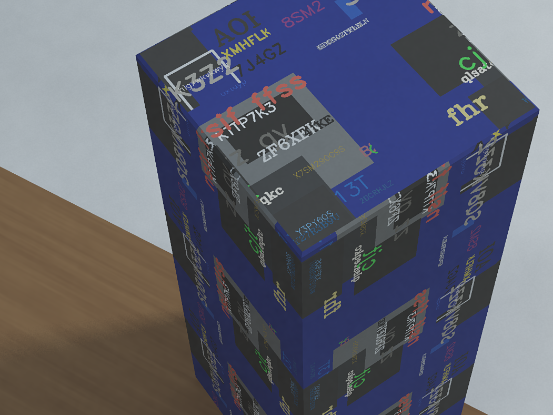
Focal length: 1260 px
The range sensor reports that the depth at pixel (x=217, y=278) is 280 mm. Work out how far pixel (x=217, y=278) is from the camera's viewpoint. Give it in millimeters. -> 280 mm.
